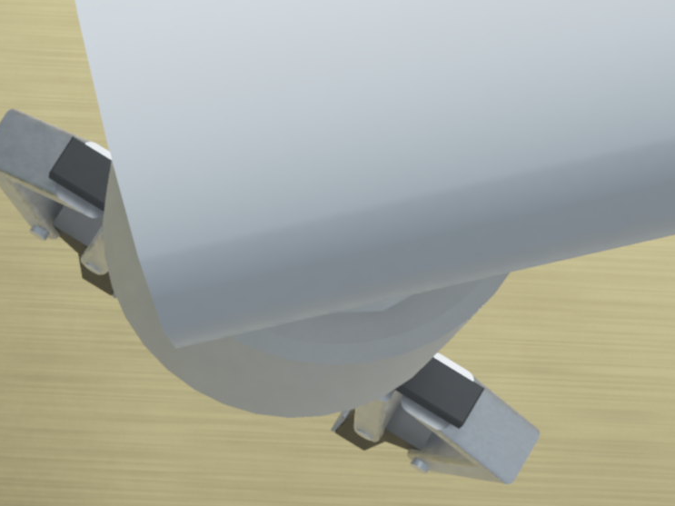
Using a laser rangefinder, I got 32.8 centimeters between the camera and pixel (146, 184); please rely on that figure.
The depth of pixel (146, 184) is 32.8 centimeters.
